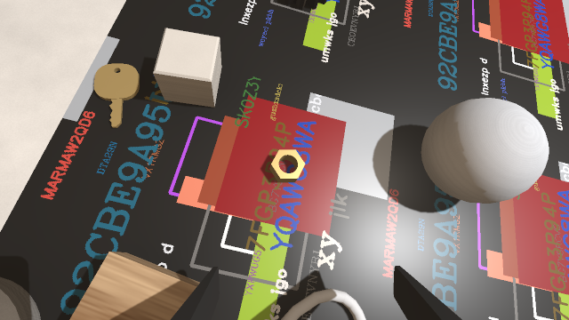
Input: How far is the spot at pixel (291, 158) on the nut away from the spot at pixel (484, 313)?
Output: 158 millimeters
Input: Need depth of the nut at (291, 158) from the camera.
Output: 194 millimeters
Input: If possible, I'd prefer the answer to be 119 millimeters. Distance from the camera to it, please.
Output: 194 millimeters
